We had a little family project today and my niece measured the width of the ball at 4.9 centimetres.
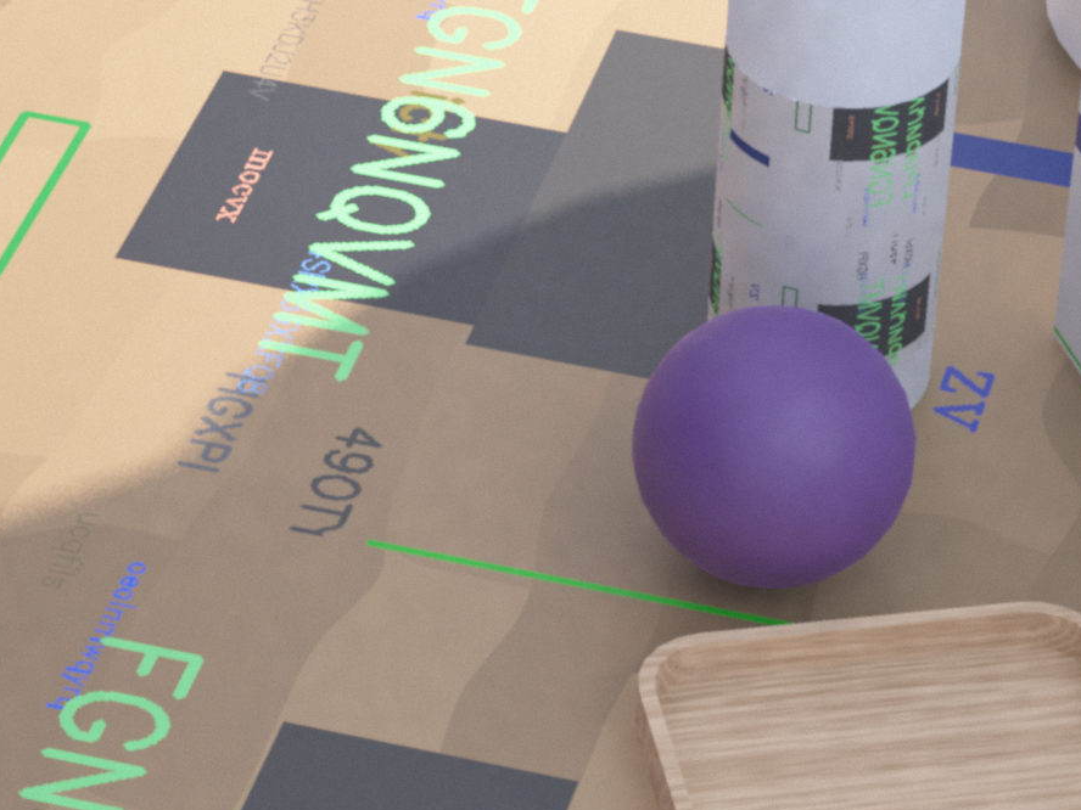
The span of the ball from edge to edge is 4.9 centimetres.
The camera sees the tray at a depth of 90 centimetres.
